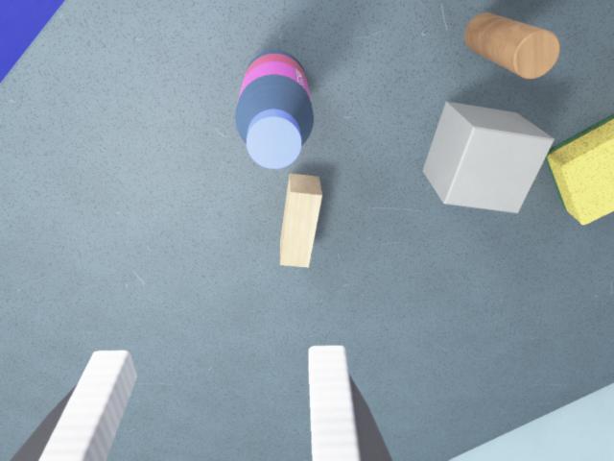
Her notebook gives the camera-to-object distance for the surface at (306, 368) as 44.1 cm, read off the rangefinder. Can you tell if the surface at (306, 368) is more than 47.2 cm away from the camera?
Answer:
No.
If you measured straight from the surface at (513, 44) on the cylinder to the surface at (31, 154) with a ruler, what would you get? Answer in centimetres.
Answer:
31.1 cm.
